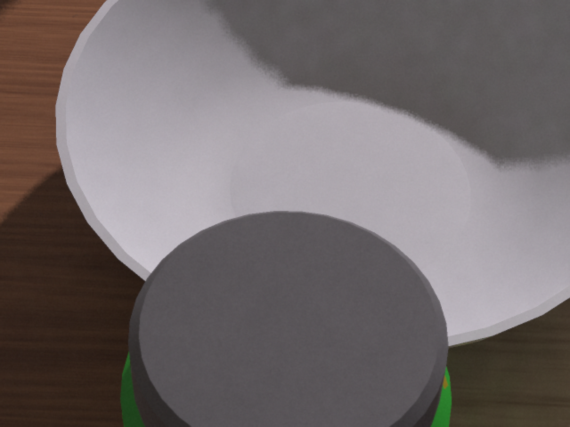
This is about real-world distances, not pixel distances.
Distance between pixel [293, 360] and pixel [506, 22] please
265 mm
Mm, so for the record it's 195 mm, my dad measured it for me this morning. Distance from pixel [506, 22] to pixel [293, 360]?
195 mm
